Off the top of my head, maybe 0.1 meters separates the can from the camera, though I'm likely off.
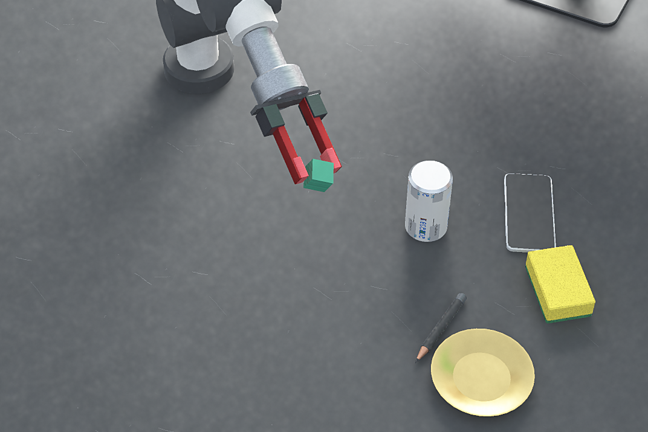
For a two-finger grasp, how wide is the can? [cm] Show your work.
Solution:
Depth ≈ 195.6 cm
Edges: (407, 198), (449, 203)
Apparent span = √((449 - 407)² + (203 - 198)²) = 42 px
Focal length ≈ 1310 px
Real span = depth · apparent span / focal length = 195.6 · 42 / 1310 = 6.3 cm
